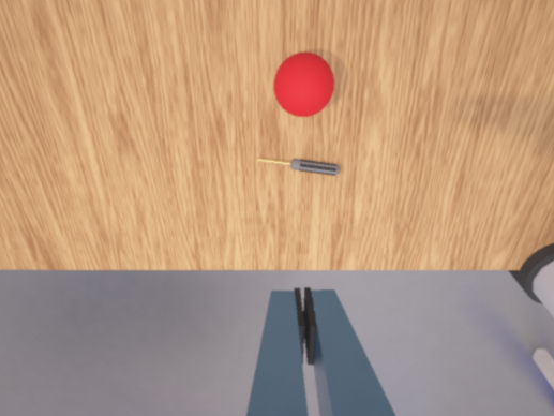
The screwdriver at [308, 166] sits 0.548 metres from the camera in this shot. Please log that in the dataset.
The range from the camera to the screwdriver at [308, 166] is 0.548 metres.
